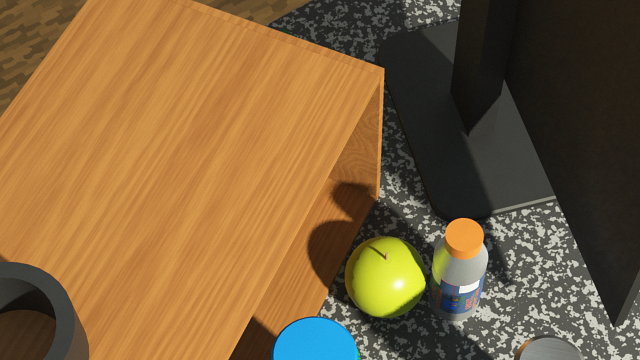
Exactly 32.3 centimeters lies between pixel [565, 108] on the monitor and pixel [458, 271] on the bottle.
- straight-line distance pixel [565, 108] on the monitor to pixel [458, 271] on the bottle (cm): 32.3
